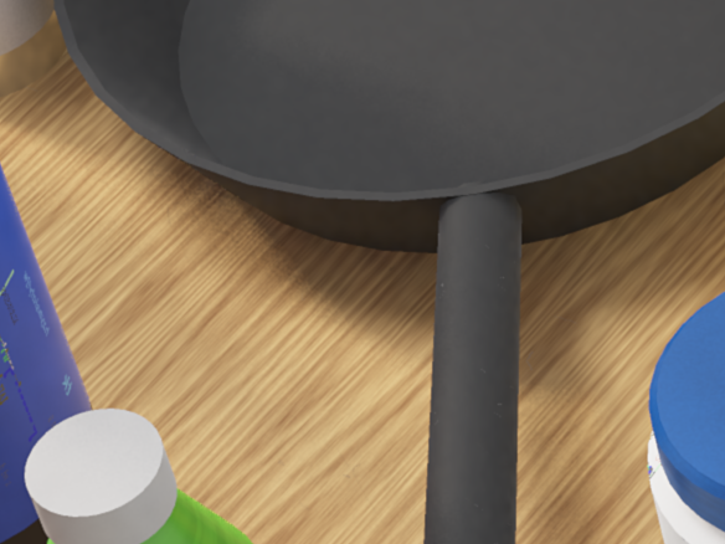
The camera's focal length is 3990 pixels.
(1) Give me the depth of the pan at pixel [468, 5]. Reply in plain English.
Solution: The range from the camera to the pan at pixel [468, 5] is 1.147 metres.
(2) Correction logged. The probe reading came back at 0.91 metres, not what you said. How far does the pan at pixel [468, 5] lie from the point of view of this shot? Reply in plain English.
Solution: The distance between the lens and the pan at pixel [468, 5] is 0.91 metres.
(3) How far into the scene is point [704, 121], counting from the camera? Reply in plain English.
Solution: The range from the camera to point [704, 121] is 0.826 metres.
